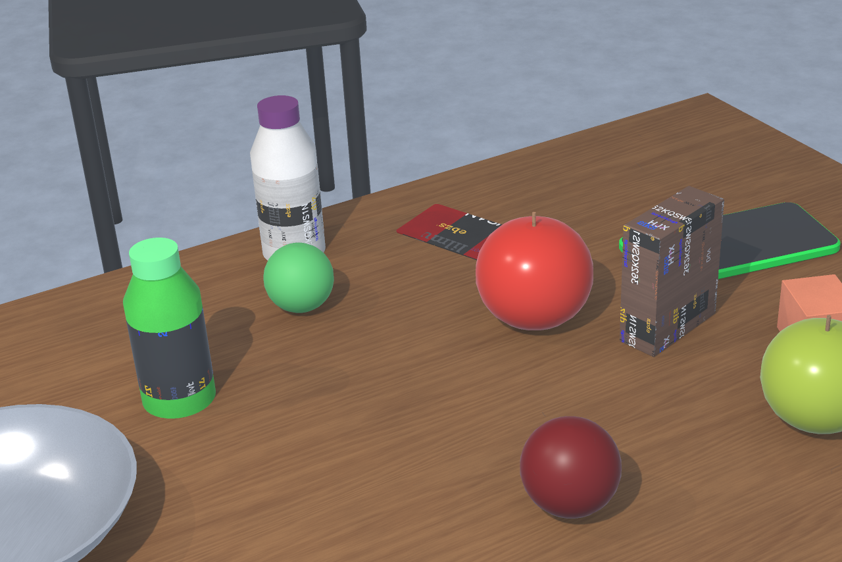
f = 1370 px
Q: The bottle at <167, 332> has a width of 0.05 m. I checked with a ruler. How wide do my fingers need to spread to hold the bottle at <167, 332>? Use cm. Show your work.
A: Physical size ≈ 5.0 cm (from the question)
Answer: 5.0 cm
